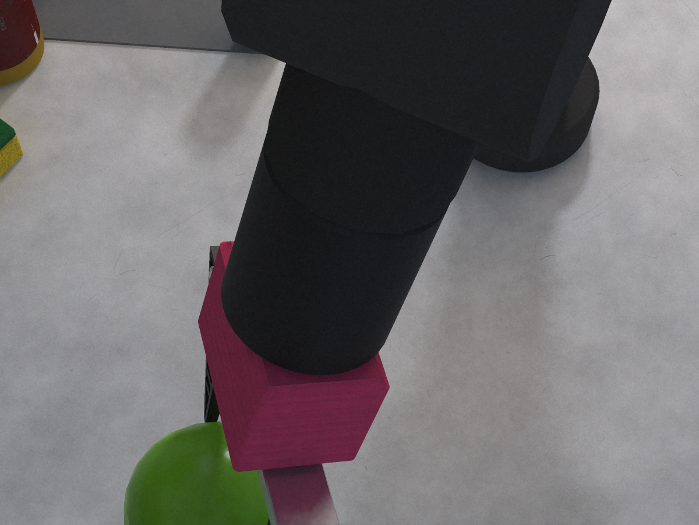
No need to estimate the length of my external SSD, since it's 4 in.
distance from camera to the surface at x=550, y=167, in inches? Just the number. 33.2
